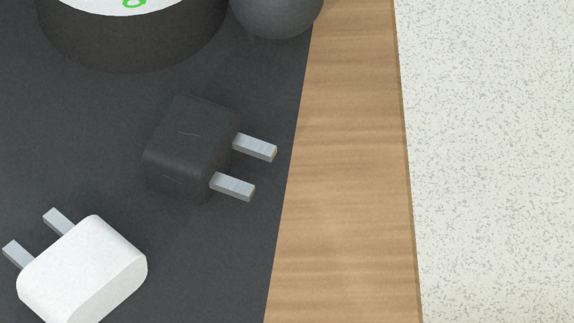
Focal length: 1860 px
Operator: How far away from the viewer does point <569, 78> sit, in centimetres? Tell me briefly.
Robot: Roughly 169 centimeters.
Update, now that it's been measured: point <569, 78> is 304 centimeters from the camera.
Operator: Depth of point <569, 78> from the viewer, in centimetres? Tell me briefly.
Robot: The depth is 304 centimeters.
